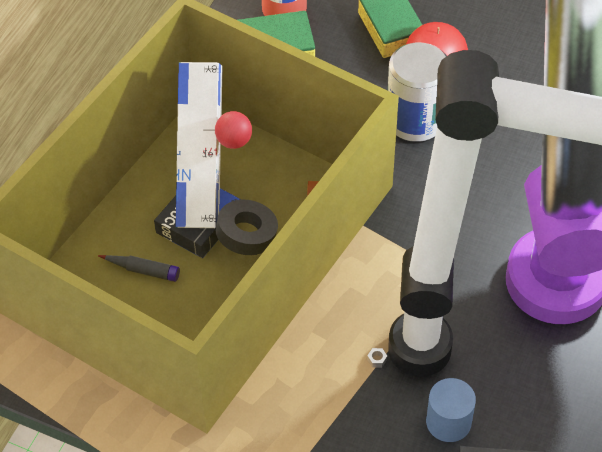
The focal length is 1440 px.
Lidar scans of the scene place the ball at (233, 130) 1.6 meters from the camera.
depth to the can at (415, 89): 1.69 meters.
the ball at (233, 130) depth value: 1.6 meters.
